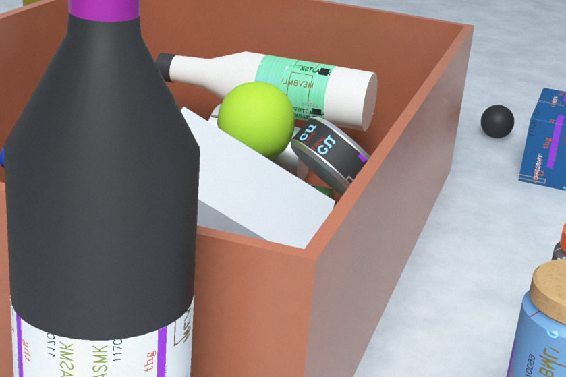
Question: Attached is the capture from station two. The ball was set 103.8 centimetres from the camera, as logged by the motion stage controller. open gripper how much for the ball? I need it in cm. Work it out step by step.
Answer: Distance ≈ 103.8 cm (as stated)
Edges: (480, 121), (514, 121)
Span in the image = 514 − 480 = 34 px
Focal length ≈ 950 px
Real span = distance × span in the image / focal length = 103.8 × 34 / 950 = 3.7 cm
